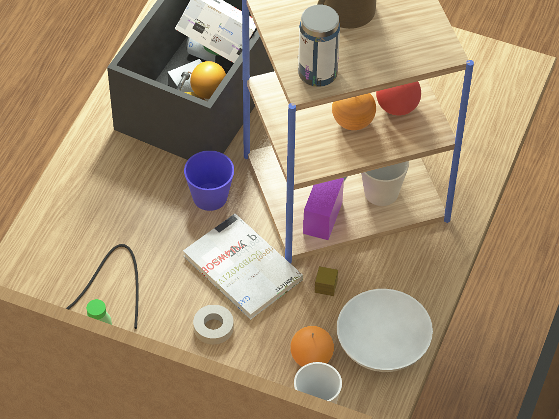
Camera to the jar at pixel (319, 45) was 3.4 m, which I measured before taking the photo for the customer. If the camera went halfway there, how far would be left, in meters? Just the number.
1.7
